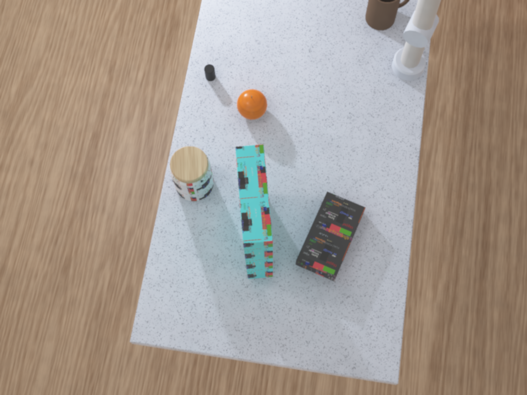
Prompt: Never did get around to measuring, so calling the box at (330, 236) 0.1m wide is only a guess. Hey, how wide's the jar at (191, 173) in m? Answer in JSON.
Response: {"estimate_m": 0.08}

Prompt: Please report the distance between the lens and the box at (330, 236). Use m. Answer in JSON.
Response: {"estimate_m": 1.61}

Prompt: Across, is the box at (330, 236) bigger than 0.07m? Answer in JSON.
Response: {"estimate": true}

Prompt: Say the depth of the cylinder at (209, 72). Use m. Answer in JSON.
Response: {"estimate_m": 1.74}

